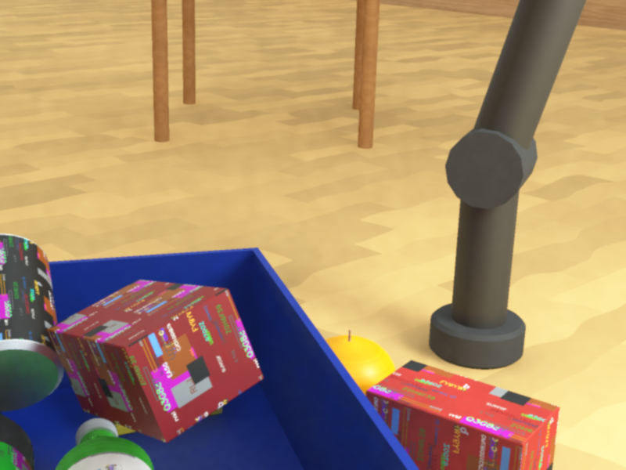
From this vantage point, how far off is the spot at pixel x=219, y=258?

approximately 846mm

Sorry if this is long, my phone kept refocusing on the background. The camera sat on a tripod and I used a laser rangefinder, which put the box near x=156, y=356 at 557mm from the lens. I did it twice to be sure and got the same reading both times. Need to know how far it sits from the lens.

557mm

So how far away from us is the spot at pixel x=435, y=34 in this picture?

approximately 3629mm

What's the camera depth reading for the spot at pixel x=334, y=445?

approximately 647mm

